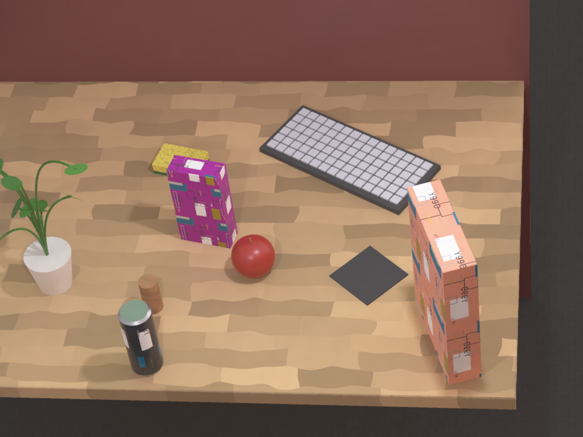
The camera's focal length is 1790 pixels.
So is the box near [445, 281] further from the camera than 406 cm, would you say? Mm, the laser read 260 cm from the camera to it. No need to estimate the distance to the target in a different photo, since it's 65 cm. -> no
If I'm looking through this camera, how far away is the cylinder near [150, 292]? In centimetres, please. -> 290
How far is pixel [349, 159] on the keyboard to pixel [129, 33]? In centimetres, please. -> 48
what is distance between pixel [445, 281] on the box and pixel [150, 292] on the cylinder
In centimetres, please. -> 54
